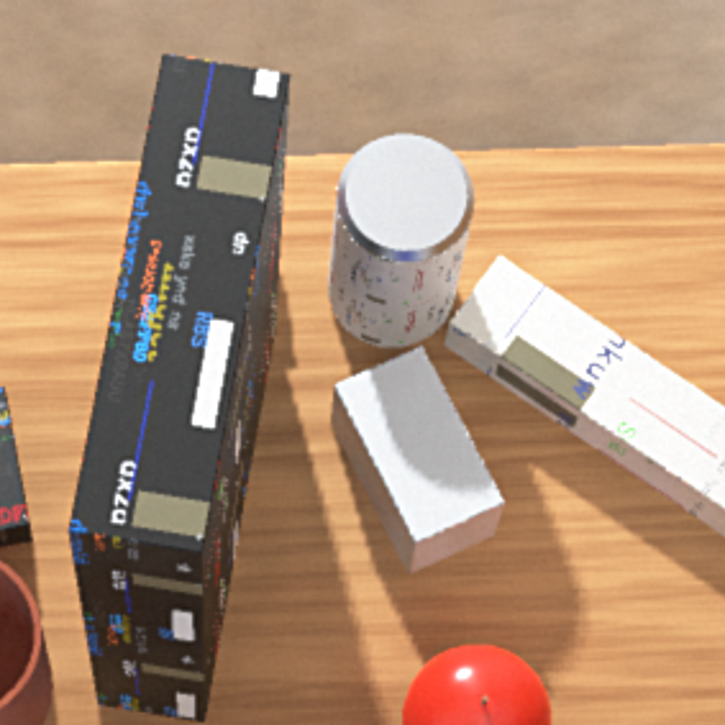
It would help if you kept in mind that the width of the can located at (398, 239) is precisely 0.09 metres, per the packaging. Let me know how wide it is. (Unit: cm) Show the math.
Real span ≈ 9.0 cm (your figure)
No estimate is needed, so the answer is 9.0 cm.
